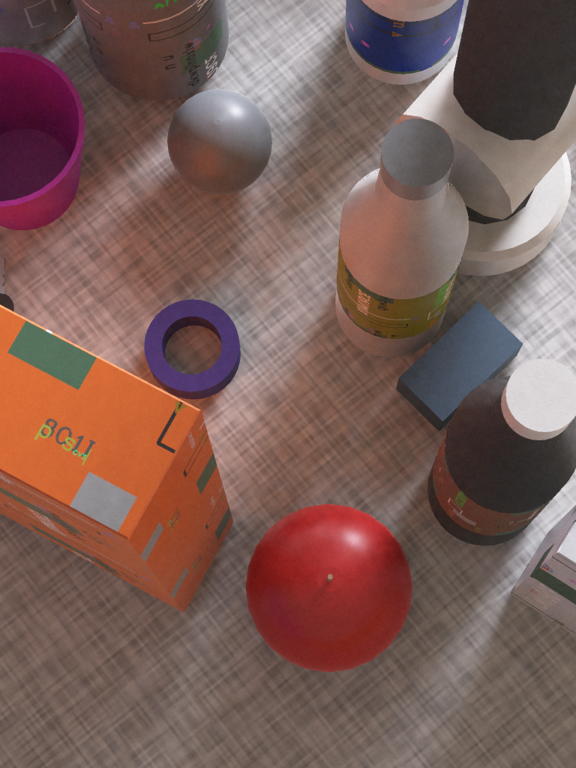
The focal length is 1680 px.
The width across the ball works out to 0.056 meters.
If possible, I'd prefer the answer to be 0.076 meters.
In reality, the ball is 0.056 meters wide.
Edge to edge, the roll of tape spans 0.05 meters.
